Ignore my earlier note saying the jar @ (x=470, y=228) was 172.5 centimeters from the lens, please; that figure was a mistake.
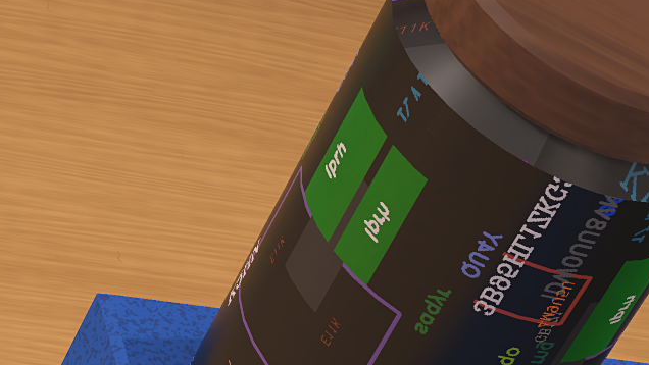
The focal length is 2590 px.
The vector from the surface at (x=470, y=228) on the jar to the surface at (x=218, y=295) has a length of 157.8 centimeters.
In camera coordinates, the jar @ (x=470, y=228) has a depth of 48.1 centimeters.
